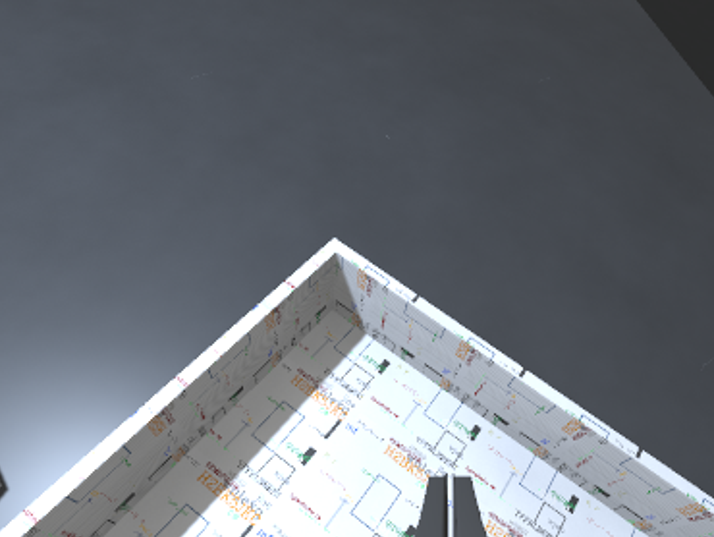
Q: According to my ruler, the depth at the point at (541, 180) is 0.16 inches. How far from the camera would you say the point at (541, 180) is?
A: That 0.16 inches doesn't fit this picture. I'd estimate 14 inches.
